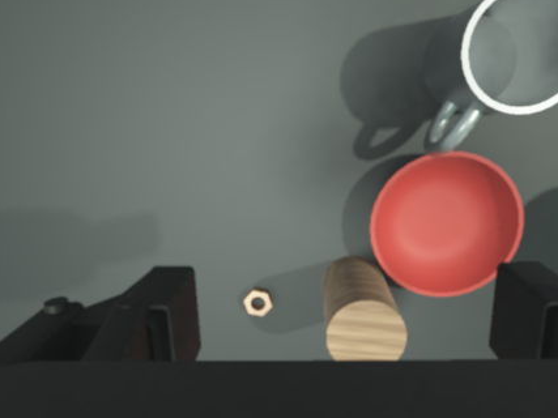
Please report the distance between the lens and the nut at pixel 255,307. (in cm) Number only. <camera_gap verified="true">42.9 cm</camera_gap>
42.9
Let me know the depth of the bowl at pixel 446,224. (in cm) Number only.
40
